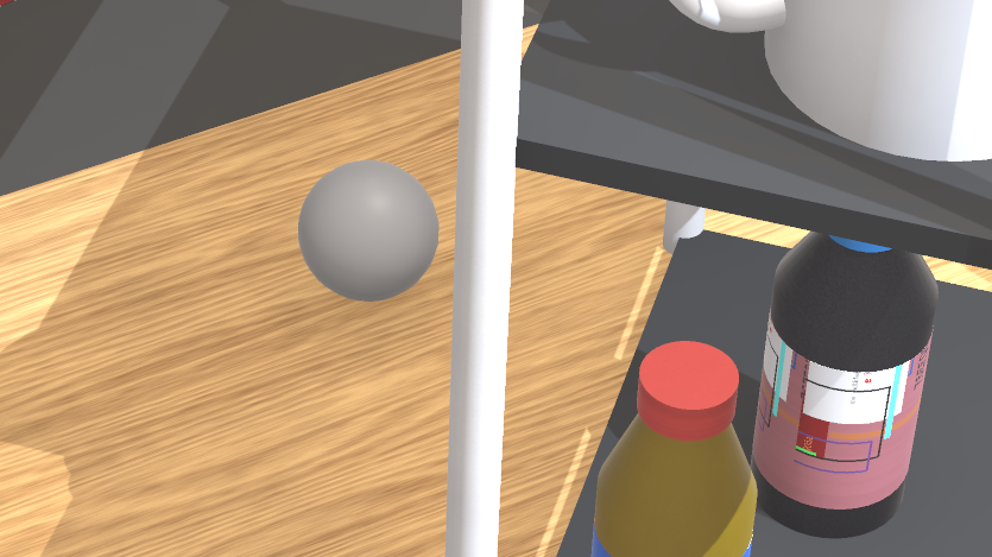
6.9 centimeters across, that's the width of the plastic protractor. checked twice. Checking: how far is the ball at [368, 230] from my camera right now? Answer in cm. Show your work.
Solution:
Physical span ≈ 5.2 cm
Edges: (298, 230), (437, 230)
Span in the image = 437 - 298 = 139 px
Focal length ≈ 3110 px
Distance from the camera = focal length × physical span / span in the image = 3110 × 5.2 / 139 = 116.3 cm
